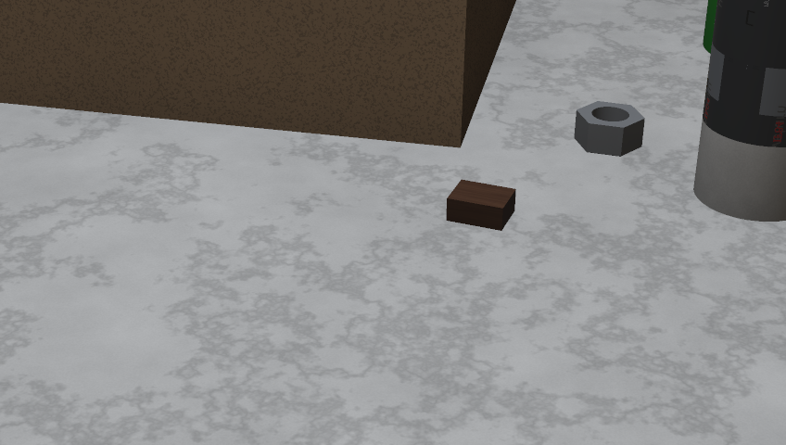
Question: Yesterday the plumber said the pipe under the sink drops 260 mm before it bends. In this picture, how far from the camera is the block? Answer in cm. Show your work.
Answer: Physical size ≈ 3.3 cm
Opposite edges: (447, 199), (513, 210)
Size in the image = √((513 − 447)² + (210 − 199)²) = 67 px
Focal length ≈ 1420 px
Depth = focal length × physical size ÷ size in the image = 1420 × 3.3 ÷ 67 = 69.9 cm
